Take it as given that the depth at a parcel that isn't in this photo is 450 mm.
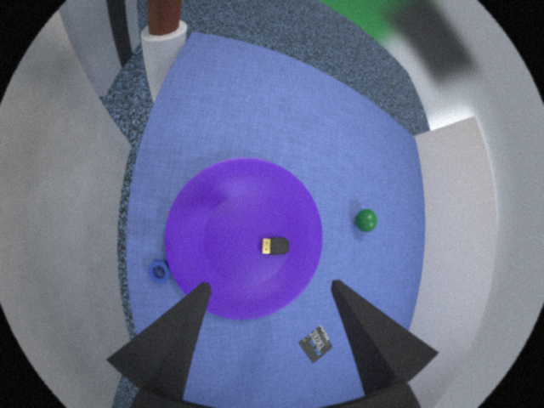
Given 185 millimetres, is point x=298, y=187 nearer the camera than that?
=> No.
